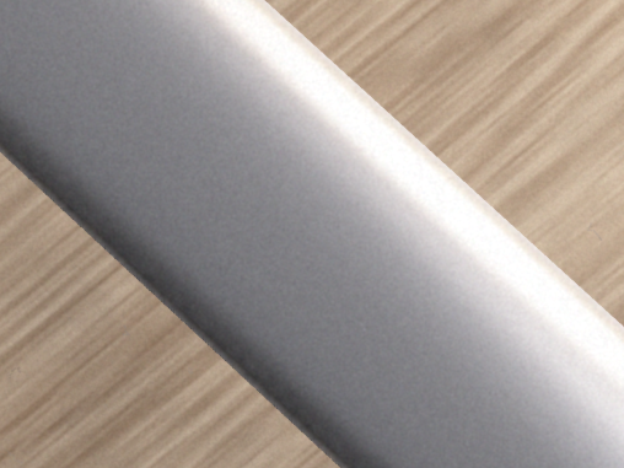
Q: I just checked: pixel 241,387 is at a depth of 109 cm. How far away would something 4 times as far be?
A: 436 cm.
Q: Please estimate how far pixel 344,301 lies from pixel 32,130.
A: 7 cm.
